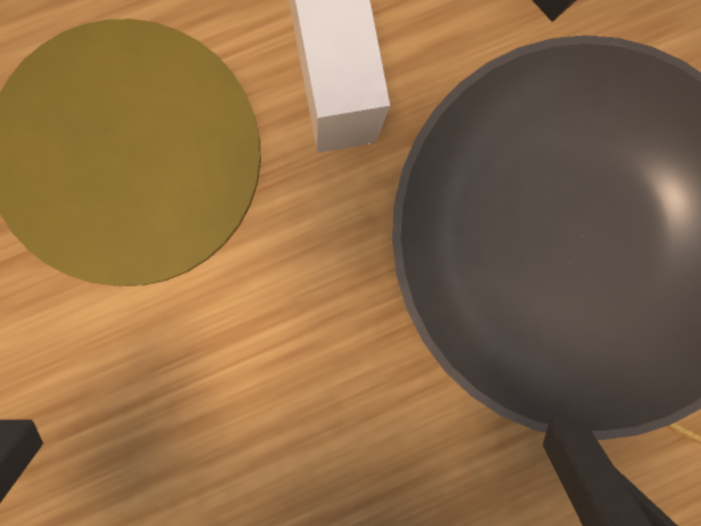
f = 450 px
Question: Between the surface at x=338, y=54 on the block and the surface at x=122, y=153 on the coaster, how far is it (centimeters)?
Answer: I get 9cm.

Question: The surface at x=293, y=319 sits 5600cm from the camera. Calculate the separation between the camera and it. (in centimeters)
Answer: Roughly 17.6cm. The 5600cm figure must have the wrong number or unit.

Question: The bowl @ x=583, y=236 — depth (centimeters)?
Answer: Depth: 18.4cm.

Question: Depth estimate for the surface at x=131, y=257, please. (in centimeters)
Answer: I'd say 17cm.

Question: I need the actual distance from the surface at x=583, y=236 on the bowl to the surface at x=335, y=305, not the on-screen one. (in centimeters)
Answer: Looks like 10.2cm.

